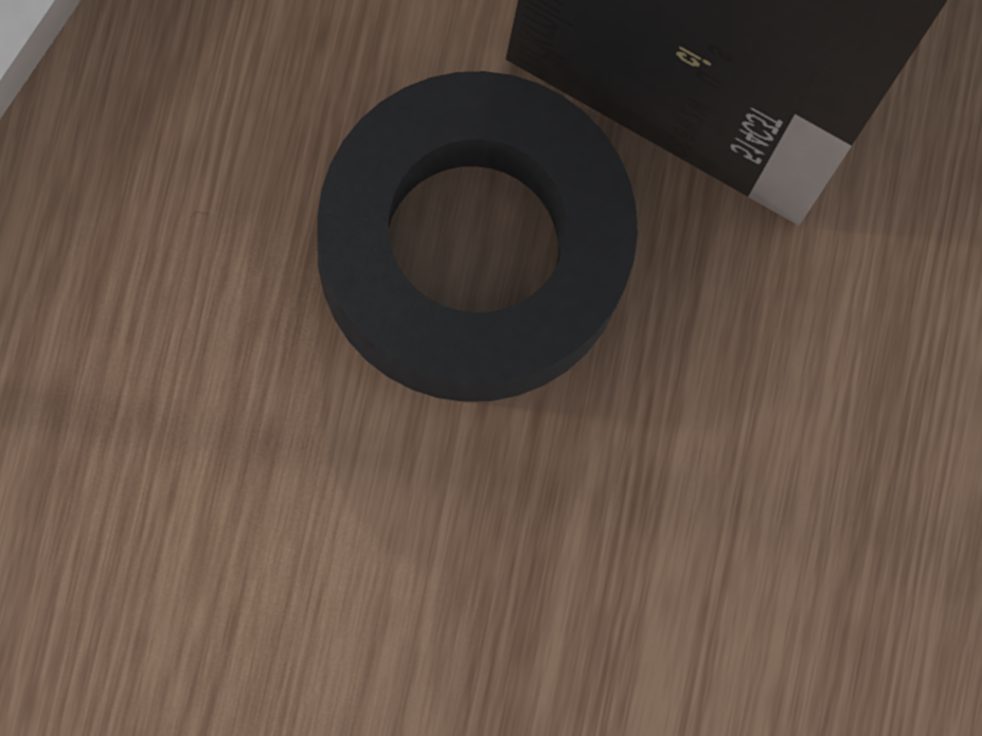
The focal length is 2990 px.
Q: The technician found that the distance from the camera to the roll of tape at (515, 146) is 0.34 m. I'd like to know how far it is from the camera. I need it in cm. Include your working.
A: Depth ≈ 34.0 cm (as stated)
So the depth is 34.0 cm.
